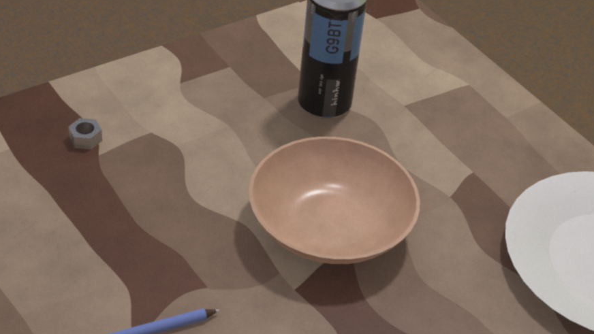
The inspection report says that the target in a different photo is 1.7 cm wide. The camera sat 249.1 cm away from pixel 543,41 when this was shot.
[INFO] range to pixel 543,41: 249.1 cm.
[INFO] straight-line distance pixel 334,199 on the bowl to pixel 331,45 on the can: 13.2 cm.
